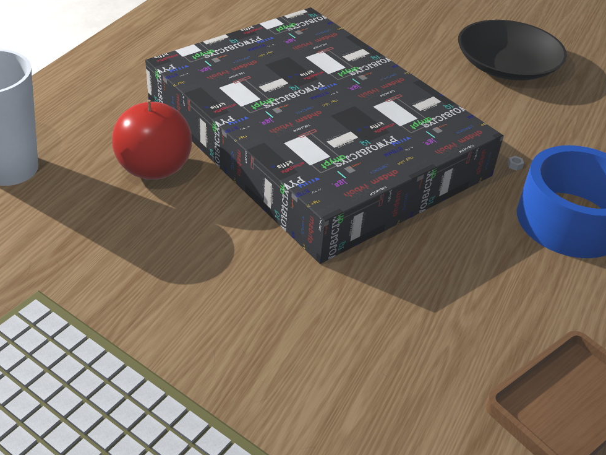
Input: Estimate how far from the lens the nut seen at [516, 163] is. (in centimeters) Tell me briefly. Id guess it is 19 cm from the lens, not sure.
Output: That's 75 cm.
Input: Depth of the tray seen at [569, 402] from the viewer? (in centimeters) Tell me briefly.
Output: That's 55.9 cm.
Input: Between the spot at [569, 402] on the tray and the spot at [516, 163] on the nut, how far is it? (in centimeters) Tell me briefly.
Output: My estimate is 26.5 cm.
